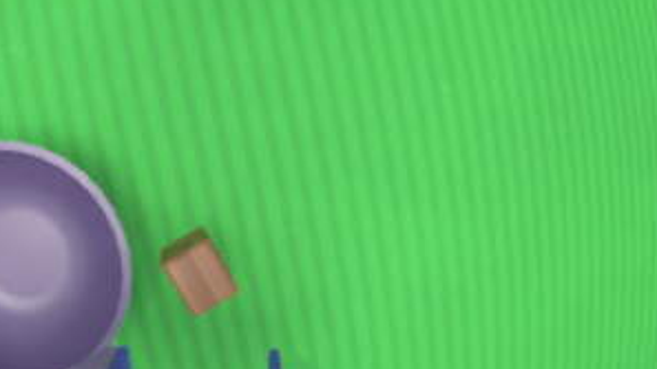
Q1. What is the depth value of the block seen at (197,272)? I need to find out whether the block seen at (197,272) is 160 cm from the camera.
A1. 17.7 cm

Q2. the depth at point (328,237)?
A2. 22.1 cm

